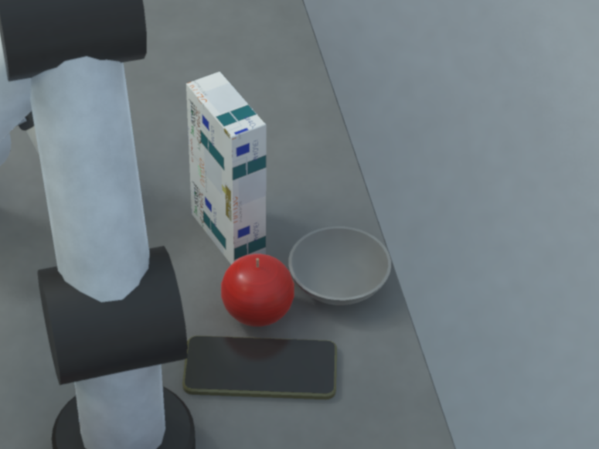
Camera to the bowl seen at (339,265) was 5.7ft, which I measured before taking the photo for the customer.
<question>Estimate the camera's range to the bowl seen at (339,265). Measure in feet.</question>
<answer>5.7ft</answer>
